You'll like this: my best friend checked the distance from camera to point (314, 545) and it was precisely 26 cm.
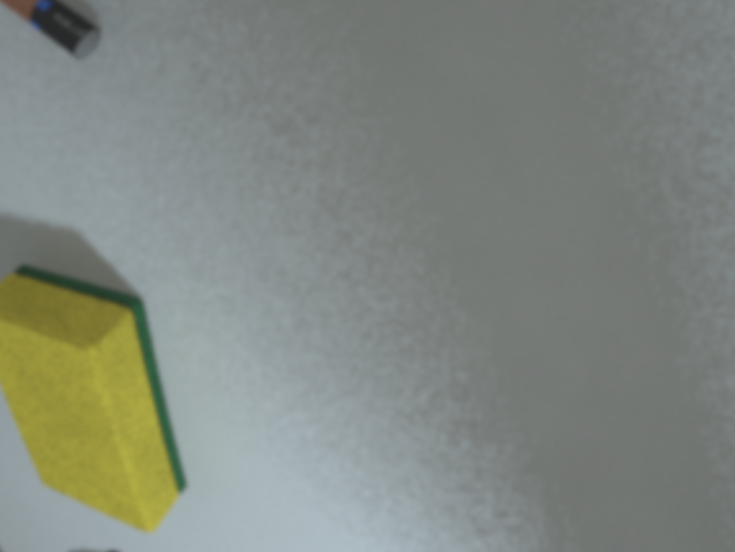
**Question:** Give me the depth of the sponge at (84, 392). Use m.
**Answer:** about 0.211 m

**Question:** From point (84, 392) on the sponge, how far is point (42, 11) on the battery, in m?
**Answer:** about 0.121 m

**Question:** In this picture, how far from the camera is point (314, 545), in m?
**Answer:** 0.26 m

